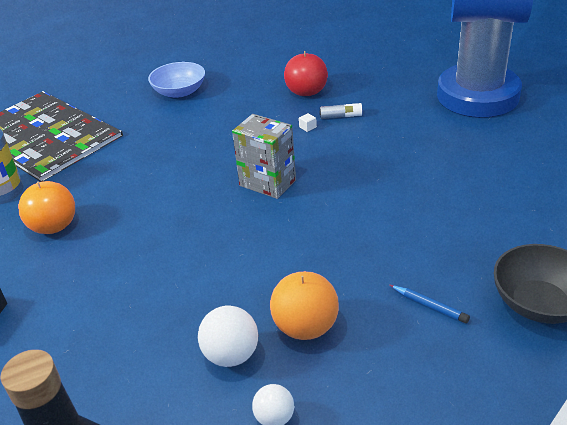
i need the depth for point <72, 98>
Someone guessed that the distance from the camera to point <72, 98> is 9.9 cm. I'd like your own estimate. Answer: Its depth is about 127.4 cm.
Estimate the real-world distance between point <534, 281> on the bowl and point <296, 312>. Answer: About 30.4 cm apart.
